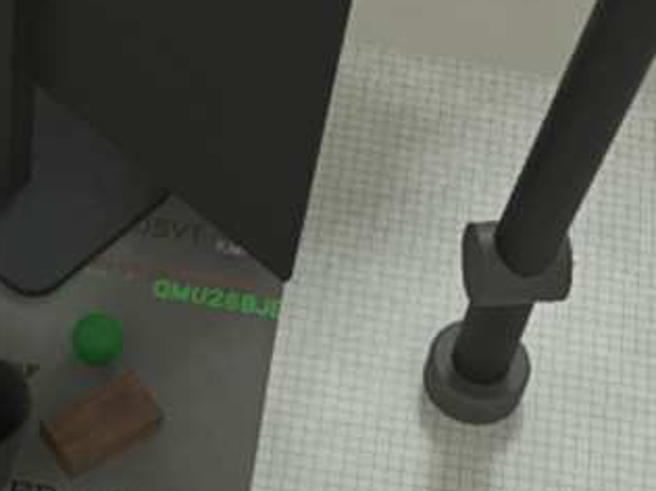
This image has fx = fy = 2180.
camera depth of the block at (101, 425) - 158 cm
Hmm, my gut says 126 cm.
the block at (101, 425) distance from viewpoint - 158 cm
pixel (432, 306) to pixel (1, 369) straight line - 36 cm
